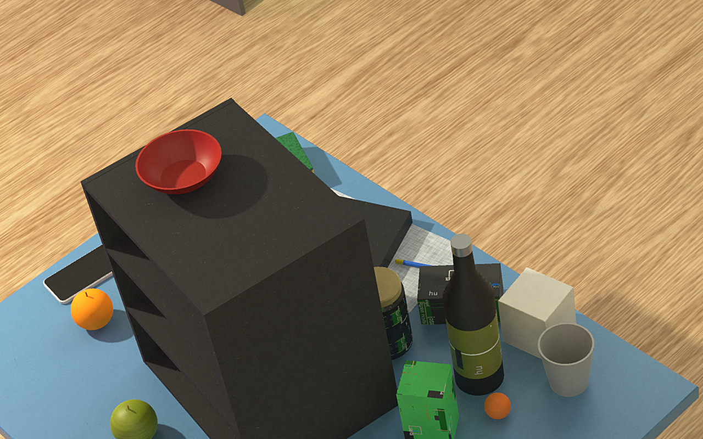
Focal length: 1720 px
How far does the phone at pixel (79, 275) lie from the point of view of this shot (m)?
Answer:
Estimated at 2.91 m.
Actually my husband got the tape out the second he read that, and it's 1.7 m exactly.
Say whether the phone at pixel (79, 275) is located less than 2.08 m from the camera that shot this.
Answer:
yes
